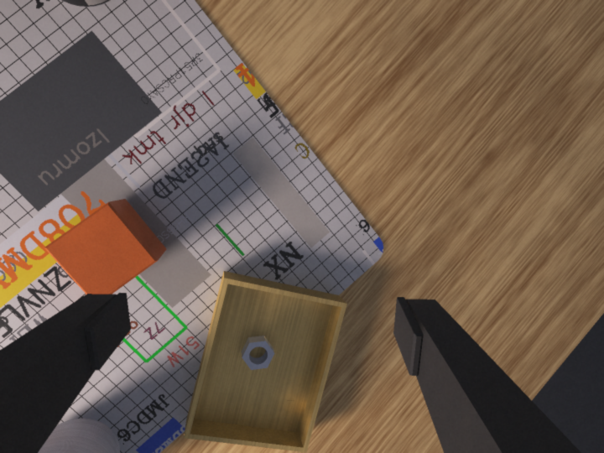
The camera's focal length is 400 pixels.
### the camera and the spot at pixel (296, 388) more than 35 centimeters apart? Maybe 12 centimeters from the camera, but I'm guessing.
no

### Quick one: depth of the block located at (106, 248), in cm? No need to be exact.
Somewhere near 22 centimeters.

